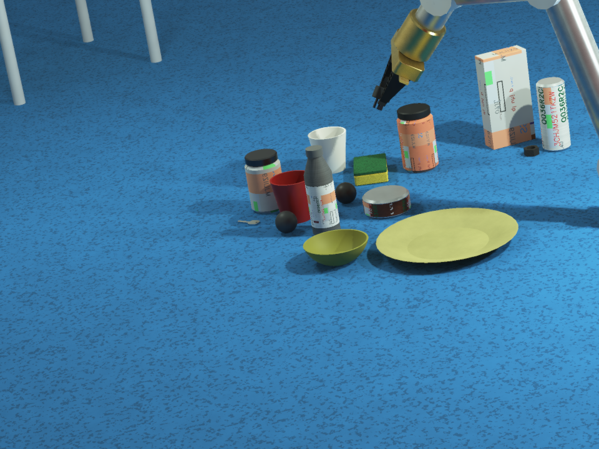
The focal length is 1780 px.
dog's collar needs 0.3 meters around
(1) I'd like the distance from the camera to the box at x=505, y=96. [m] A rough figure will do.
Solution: 3.4 meters
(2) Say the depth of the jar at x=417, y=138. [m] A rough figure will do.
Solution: 3.3 meters
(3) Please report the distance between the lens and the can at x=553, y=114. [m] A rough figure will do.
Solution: 3.3 meters
